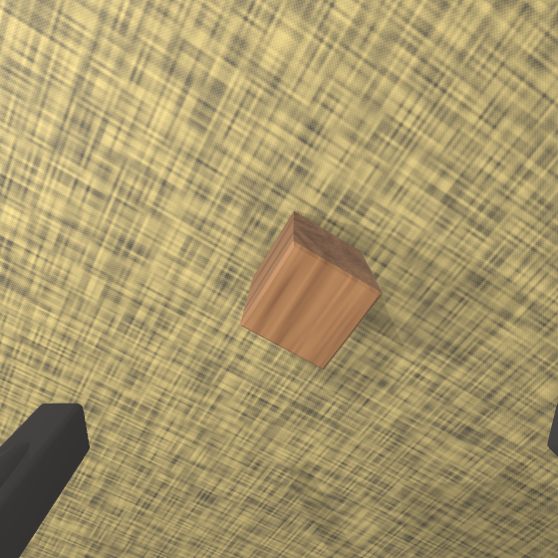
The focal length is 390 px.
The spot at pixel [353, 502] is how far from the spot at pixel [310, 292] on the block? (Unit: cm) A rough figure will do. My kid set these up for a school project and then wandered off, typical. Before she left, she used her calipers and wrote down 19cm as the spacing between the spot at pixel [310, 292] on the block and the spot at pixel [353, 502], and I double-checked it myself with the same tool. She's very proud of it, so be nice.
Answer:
19cm
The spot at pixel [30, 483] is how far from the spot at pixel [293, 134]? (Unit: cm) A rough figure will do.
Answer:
About 16cm
